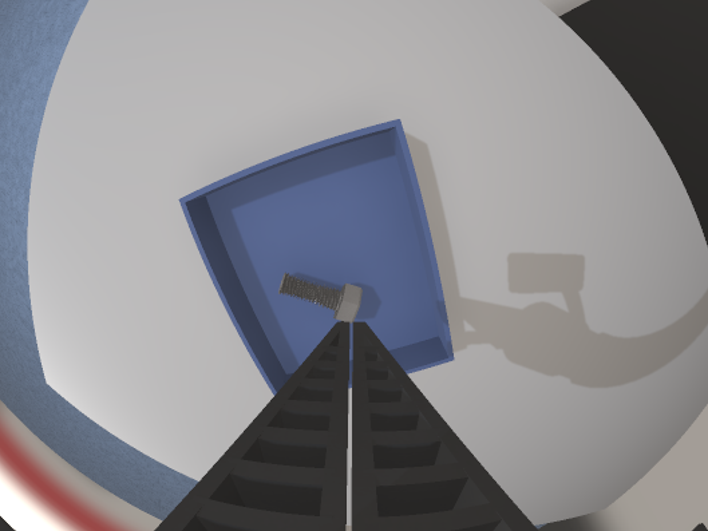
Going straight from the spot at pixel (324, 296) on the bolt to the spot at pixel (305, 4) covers 20.5 centimetres.
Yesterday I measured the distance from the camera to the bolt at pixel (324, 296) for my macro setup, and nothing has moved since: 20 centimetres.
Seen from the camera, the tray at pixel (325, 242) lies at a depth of 20.5 centimetres.
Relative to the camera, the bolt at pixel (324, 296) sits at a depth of 20 centimetres.
